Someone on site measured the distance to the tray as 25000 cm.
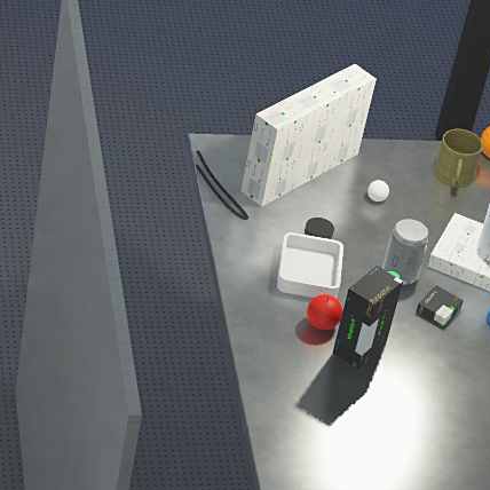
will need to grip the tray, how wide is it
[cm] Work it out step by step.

25000 cm can't be right, so I'll go by the picture.
Distance ≈ 413.0 cm
Endpoints: (279, 261), (340, 271)
Span in the image = sqrt((340 - 279)^2 + (271 - 261)^2) = 62 px
Focal length ≈ 2140 px
Real span = distance * span in the image / focal length = 413.0 * 62 / 2140 = 12.0 cm
